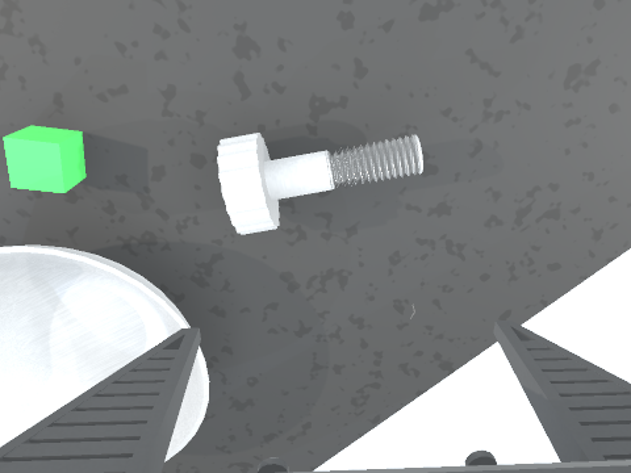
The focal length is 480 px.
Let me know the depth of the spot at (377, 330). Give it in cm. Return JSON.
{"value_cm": 30.7}

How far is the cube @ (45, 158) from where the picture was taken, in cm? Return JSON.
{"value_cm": 23.1}

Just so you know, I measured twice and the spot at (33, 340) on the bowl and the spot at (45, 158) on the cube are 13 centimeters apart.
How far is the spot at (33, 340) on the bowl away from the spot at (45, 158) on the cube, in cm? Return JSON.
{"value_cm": 13}

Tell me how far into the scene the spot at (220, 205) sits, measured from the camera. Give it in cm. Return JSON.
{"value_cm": 26.3}

